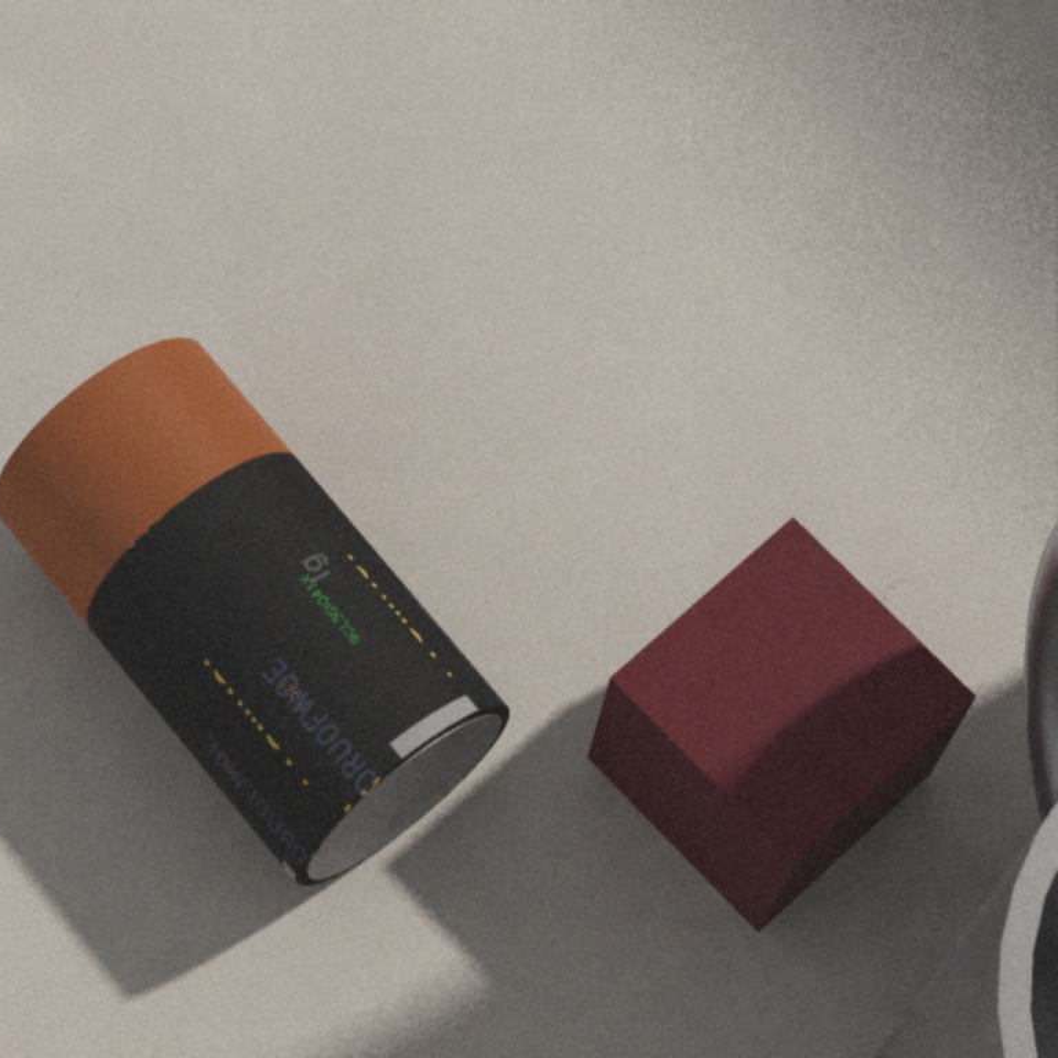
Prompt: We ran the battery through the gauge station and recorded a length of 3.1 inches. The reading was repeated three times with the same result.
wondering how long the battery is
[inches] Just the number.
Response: 3.1

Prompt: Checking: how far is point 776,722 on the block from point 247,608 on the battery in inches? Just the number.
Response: 2.9

